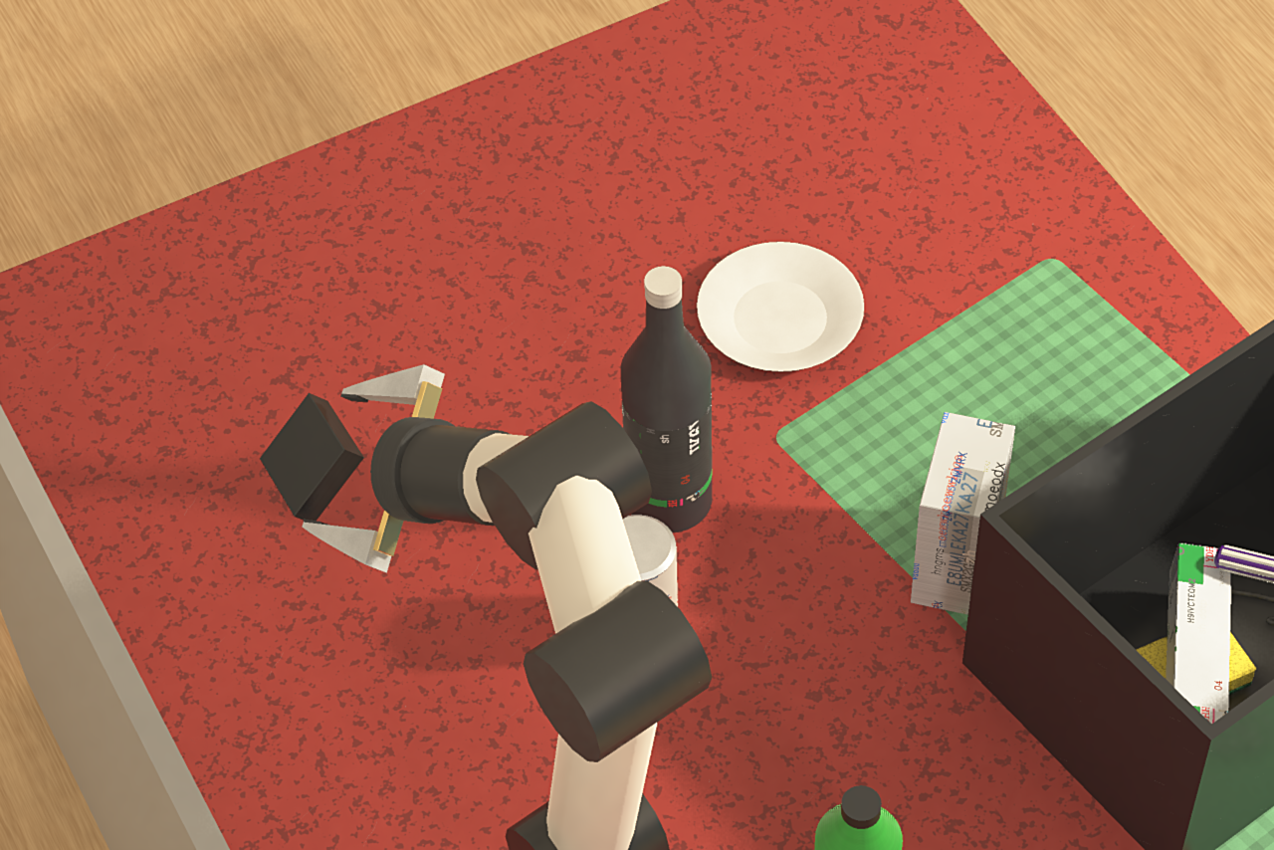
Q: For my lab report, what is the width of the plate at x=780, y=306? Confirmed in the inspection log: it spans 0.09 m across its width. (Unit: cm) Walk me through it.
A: Real size = 9.0 cm (given)
Answer: 9.0 cm
